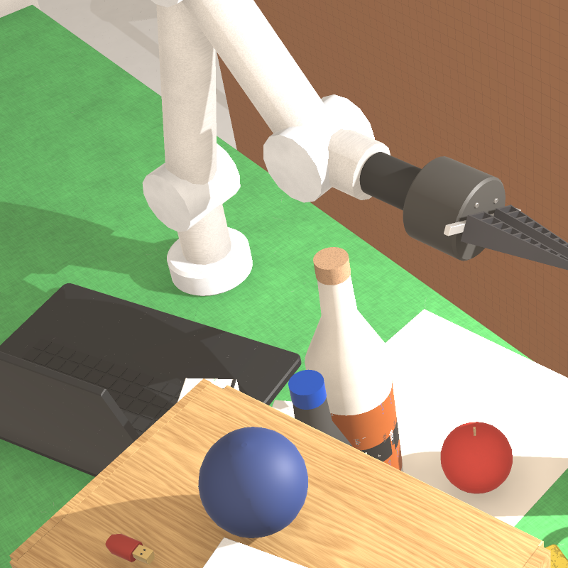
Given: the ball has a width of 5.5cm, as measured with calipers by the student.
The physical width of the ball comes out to 5.5cm.
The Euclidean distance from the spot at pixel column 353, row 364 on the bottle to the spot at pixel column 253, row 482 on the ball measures 23.6cm.
